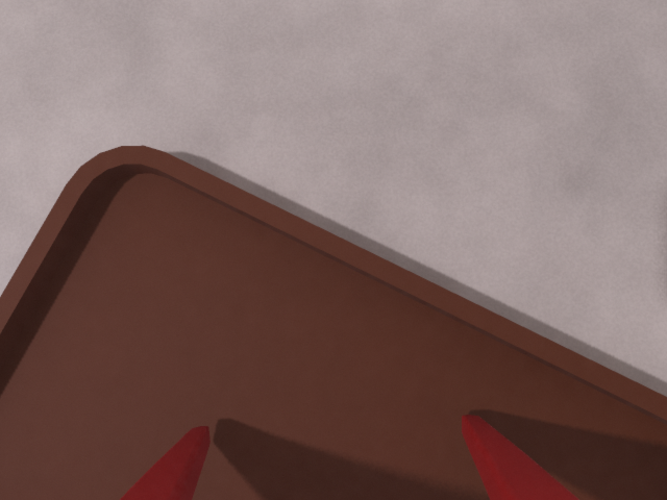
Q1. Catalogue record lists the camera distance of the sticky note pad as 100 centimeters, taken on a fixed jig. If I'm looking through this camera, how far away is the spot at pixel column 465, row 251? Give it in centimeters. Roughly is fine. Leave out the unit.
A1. 15

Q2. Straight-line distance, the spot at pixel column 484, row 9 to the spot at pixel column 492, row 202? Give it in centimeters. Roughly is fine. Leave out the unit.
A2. 6

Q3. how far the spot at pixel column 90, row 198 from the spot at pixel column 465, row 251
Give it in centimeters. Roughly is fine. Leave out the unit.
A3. 11

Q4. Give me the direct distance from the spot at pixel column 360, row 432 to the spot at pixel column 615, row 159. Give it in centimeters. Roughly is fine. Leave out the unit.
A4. 10

